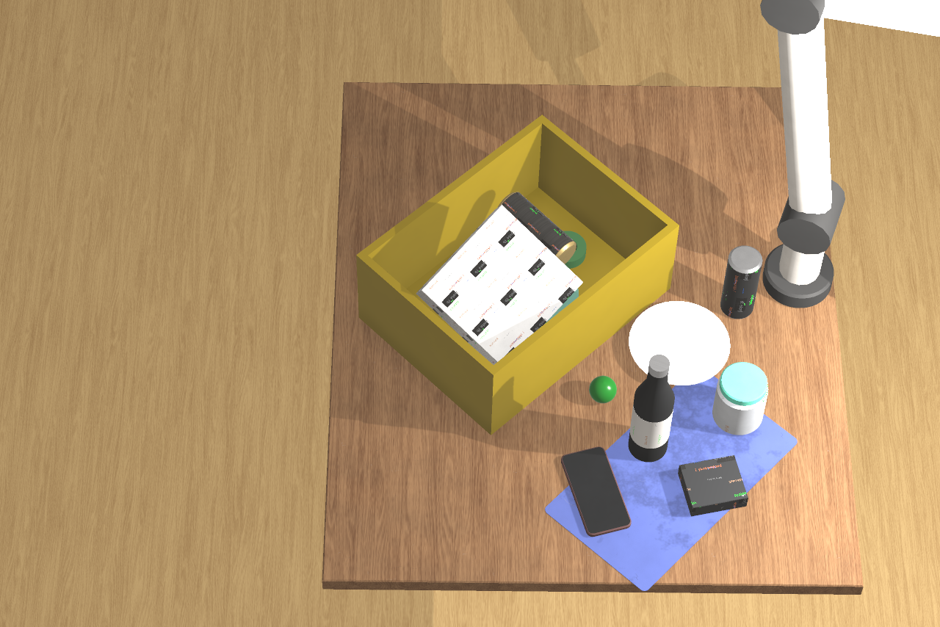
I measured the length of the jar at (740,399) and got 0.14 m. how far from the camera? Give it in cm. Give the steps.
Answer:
Physical size ≈ 14.0 cm (given)
Edges: (733, 434), (747, 363)
Apparent size = √((747 − 733)² + (434 − 363)²) = 72 px
Focal length ≈ 2440 px
Depth = focal length × physical size / apparent size = 2440 × 14.0 / 72 = 474.4 cm
